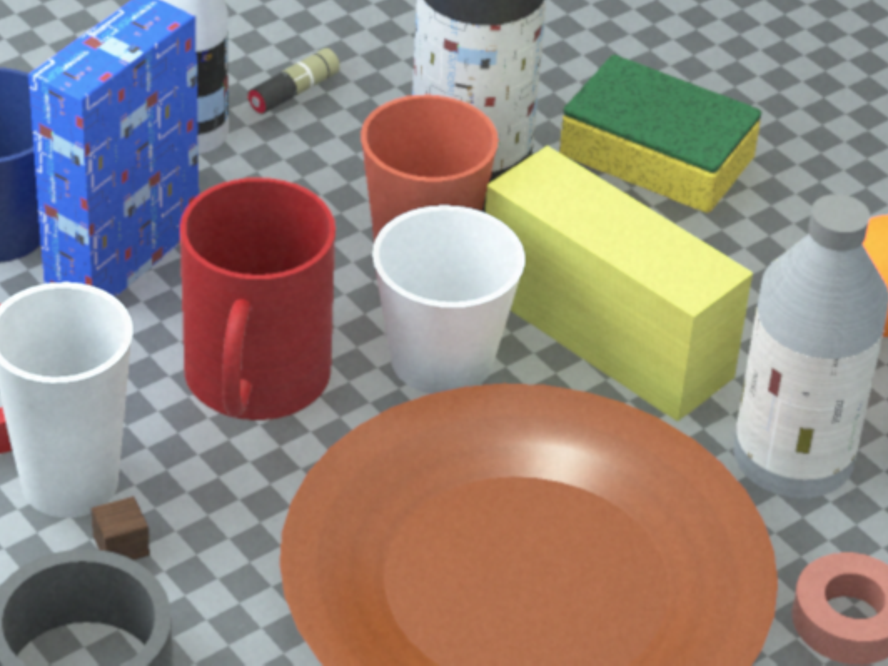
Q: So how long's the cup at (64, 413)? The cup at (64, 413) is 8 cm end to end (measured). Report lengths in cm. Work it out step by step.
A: Physical span = 8.0 cm, as given
No estimate is needed, so the answer is 8.0 cm.
